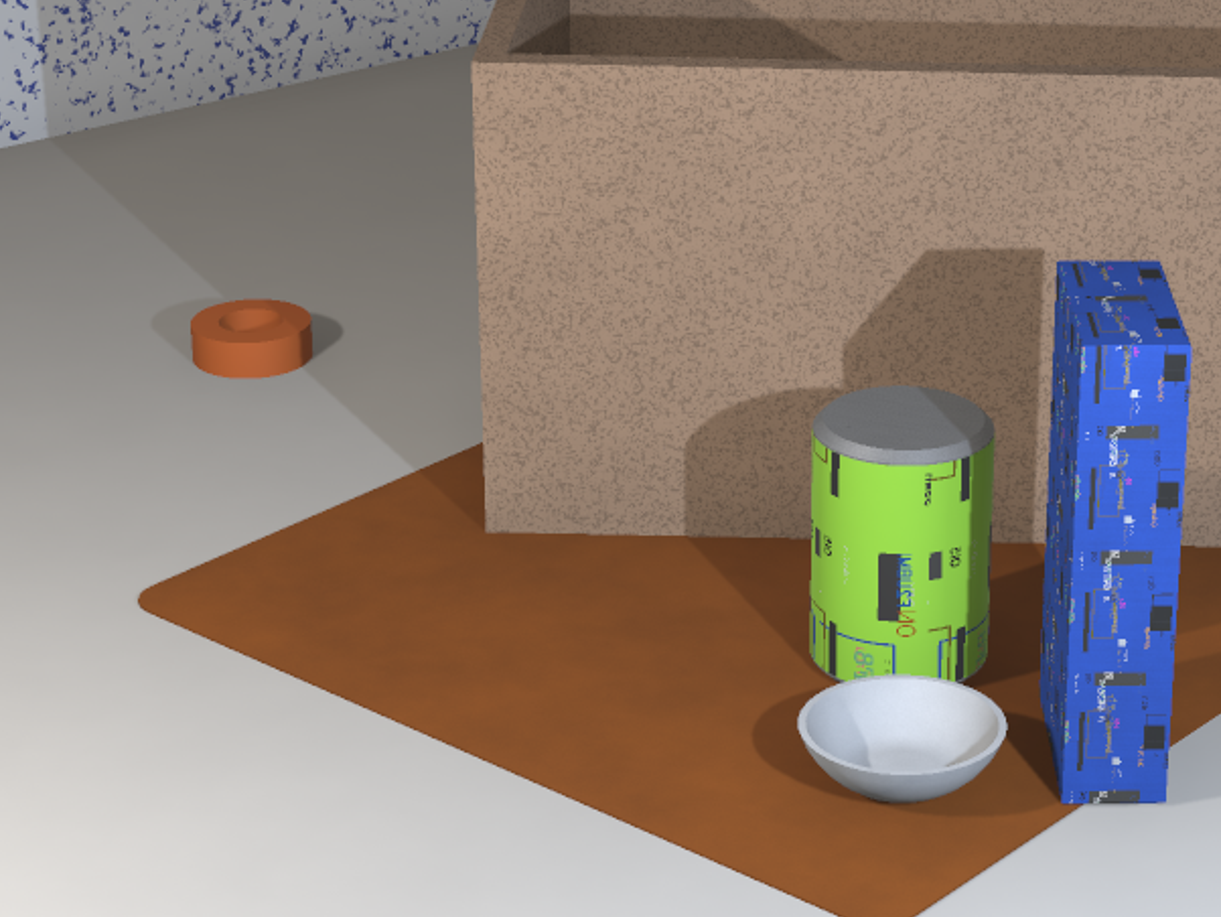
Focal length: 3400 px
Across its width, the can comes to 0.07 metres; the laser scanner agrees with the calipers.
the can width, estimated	0.07 metres
